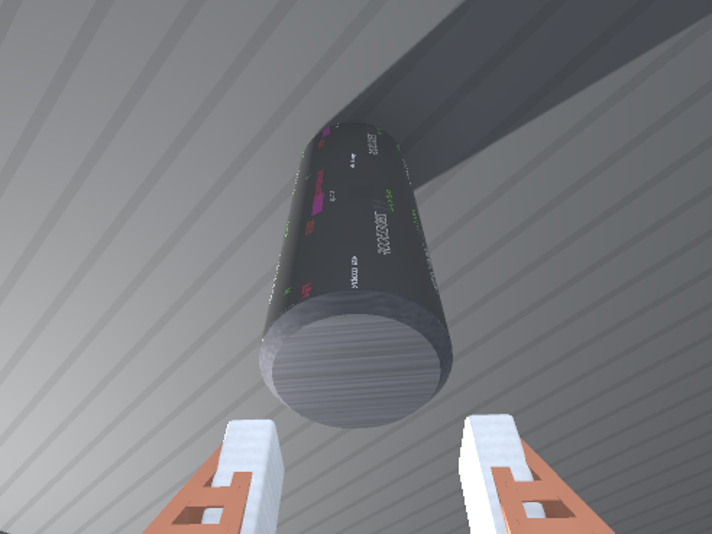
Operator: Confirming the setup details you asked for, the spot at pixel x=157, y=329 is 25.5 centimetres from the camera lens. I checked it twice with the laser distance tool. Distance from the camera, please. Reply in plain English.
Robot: The scene depth at the spot at pixel x=157, y=329 is 25.5 centimetres.
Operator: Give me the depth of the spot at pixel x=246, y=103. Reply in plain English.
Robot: The camera sees the spot at pixel x=246, y=103 at a depth of 18.6 centimetres.
